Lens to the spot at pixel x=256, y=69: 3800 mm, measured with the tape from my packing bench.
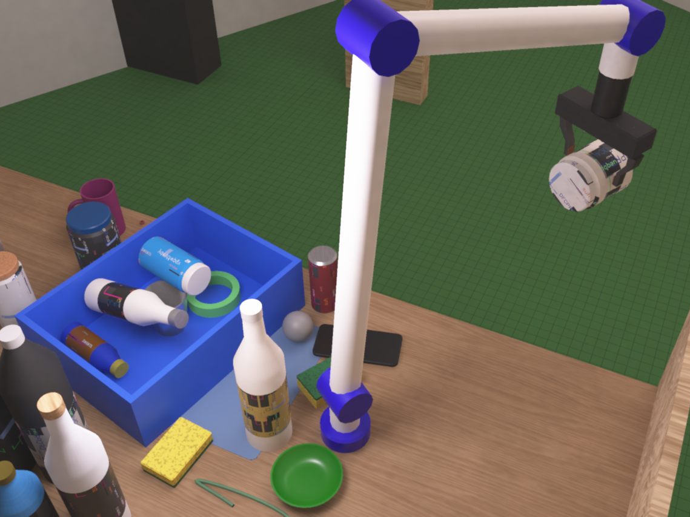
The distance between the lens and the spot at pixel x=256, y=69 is 3800 mm.
